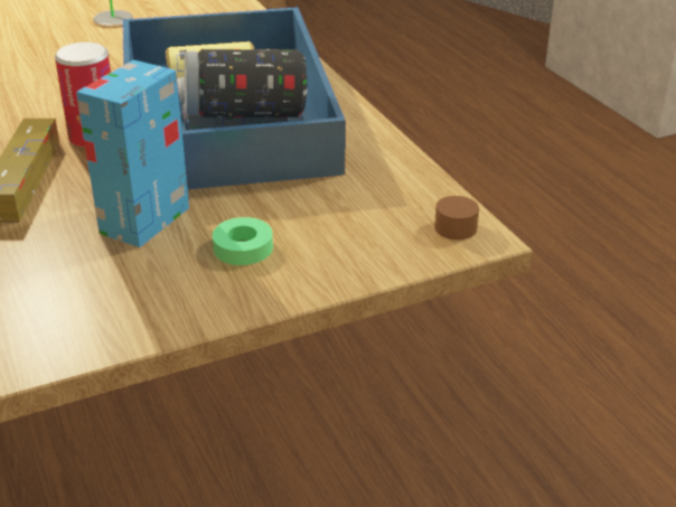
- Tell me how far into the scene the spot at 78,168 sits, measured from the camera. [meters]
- The spot at 78,168 sits about 1.197 metres away.
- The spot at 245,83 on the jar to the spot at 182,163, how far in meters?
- About 0.134 metres, straight-line.
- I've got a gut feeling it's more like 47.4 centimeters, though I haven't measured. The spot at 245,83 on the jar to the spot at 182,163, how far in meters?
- My estimate is 0.134 metres.
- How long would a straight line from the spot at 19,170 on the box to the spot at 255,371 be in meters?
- Close to 1.058 metres.
